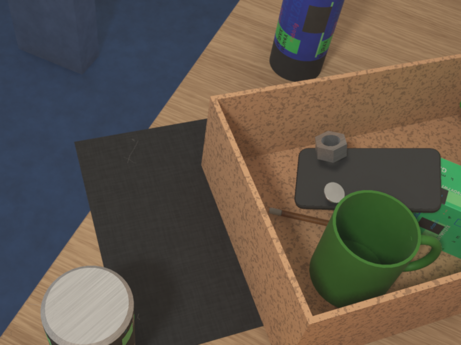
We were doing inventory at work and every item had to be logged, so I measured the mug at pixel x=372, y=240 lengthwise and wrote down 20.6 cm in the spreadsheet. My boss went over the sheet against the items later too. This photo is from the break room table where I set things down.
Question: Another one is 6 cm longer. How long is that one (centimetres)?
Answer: 26.6 cm.

